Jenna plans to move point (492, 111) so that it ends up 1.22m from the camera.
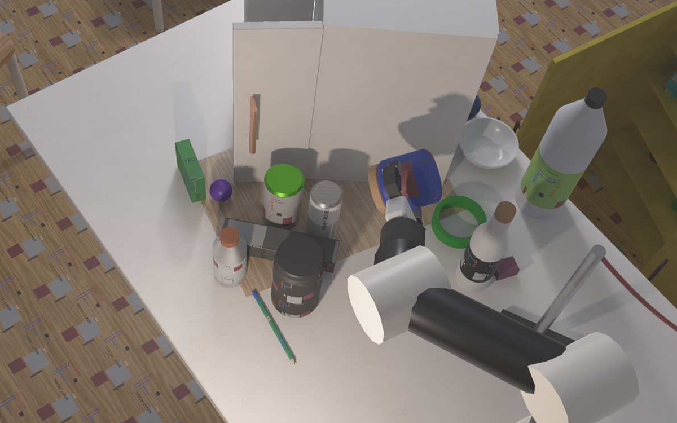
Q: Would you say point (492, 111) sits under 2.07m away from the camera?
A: No.
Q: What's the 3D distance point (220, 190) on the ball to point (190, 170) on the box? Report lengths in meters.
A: 0.06m.
